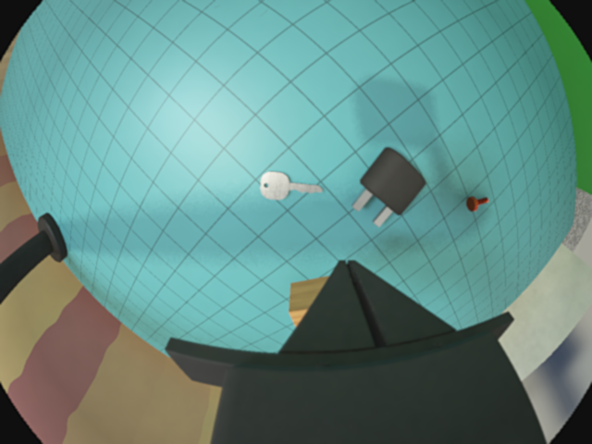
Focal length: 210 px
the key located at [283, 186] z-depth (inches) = 6
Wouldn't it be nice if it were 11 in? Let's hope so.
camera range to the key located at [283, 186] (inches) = 6
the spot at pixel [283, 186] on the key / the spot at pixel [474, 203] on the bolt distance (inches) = 7
